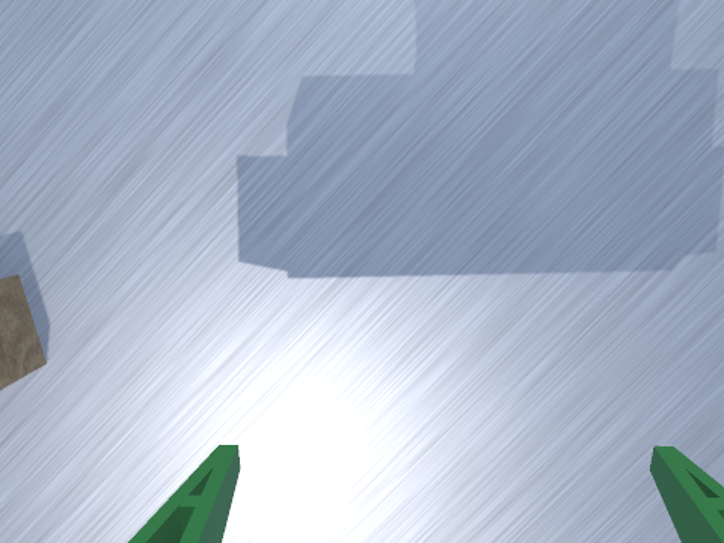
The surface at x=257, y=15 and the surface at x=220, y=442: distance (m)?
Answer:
About 0.12 meters.
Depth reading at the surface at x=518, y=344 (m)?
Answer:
About 0.19 meters.
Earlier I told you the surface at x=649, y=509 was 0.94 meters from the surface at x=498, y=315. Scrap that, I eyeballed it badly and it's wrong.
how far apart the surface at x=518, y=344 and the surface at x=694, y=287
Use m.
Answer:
About 0.05 meters.
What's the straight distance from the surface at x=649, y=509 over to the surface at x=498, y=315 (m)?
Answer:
About 0.07 meters.
